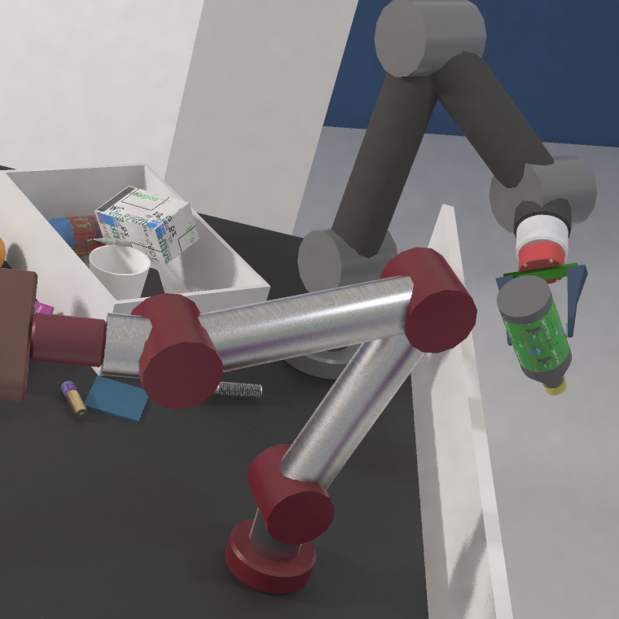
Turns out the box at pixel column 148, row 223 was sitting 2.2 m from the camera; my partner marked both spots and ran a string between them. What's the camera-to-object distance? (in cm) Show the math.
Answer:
Distance = 220.0 cm (your figure)
Answer: 220.0 cm
